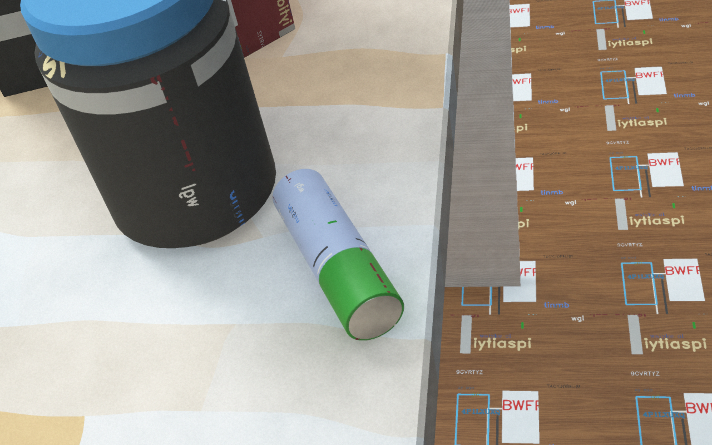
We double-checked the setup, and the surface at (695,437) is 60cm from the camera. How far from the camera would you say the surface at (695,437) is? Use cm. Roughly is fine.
60
